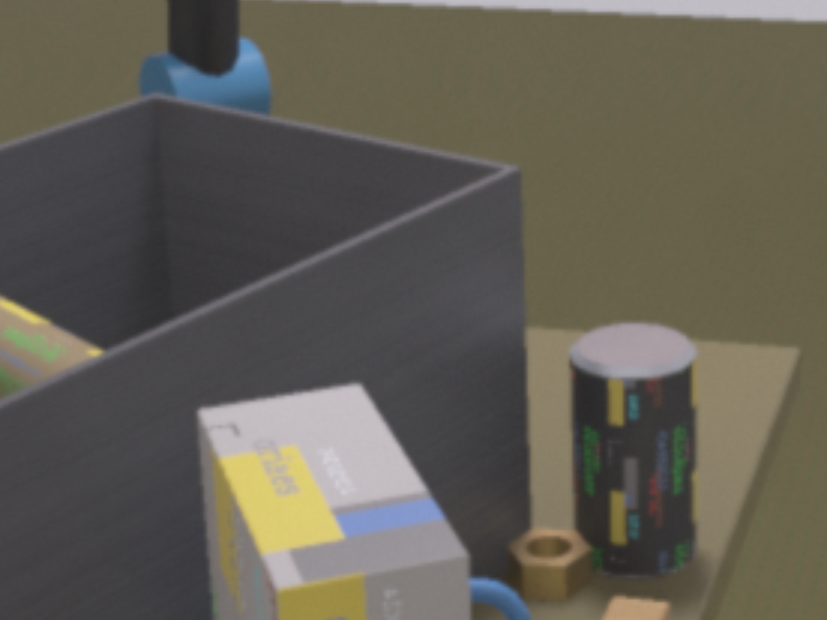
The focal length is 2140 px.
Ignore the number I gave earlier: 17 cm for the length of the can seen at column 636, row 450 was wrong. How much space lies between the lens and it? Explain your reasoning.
Physical size ~ 13.3 cm
Edges: (633, 324), (633, 579)
Apparent size = 579 - 324 = 255 px
Distance = focal length * physical size / apparent size = 2140 * 13.3 / 255 = 111.6 cm
